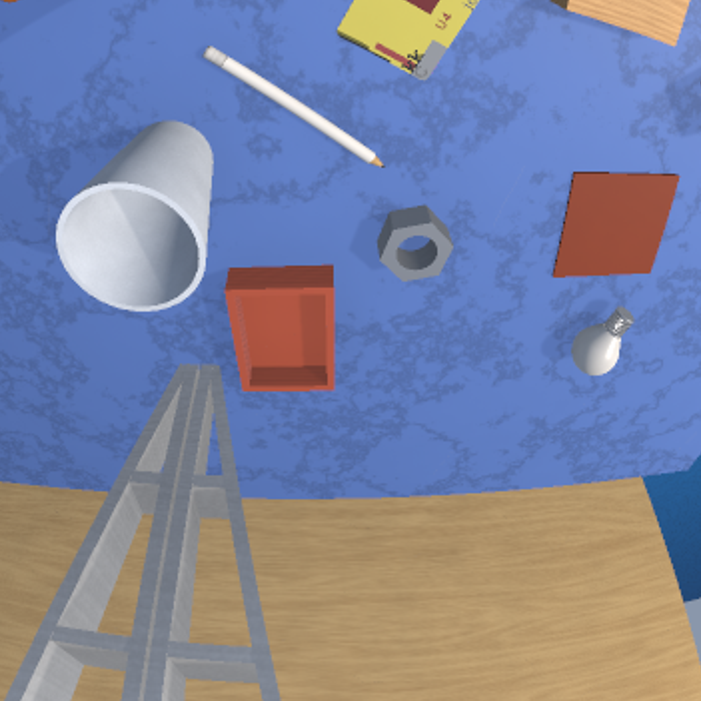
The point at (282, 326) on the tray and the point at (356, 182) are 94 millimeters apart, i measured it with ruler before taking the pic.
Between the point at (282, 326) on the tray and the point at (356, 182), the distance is 94 millimeters.
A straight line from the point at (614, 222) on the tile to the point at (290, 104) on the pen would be 173 millimeters long.
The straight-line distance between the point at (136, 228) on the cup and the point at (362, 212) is 104 millimeters.
